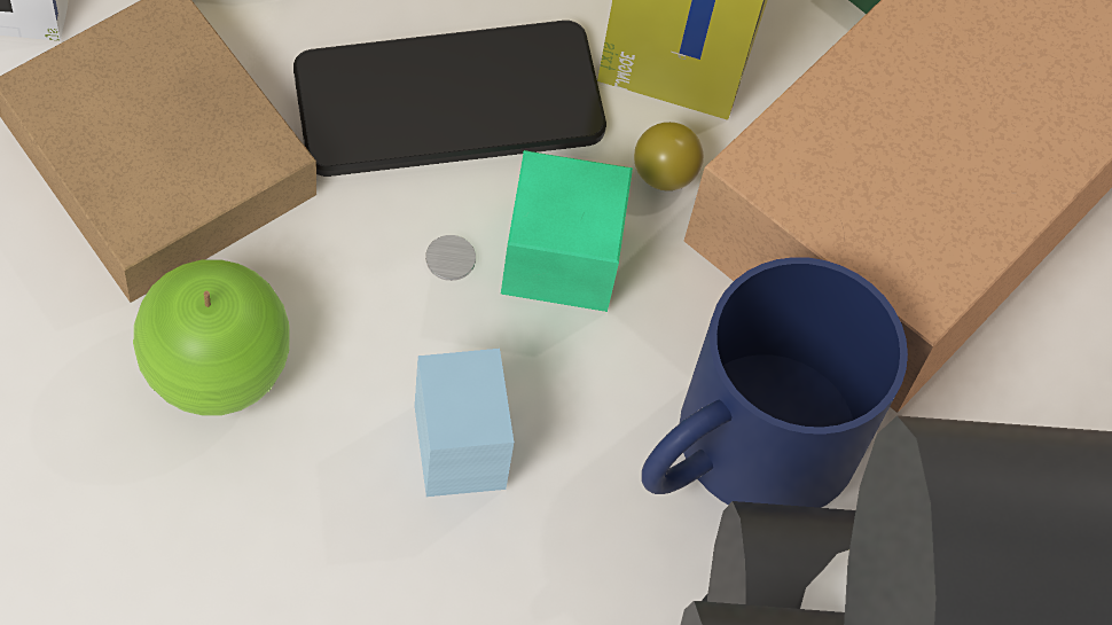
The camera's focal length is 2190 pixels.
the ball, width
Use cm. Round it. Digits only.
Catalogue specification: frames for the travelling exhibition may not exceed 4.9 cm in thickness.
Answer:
3
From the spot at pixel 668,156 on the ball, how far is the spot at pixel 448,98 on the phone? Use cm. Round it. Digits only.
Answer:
11
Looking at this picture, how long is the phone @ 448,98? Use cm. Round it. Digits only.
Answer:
14
